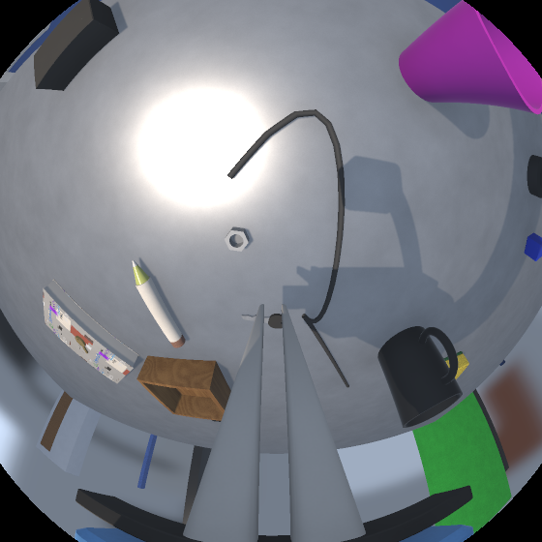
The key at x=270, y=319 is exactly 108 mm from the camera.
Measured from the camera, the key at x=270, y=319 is 108 mm away.
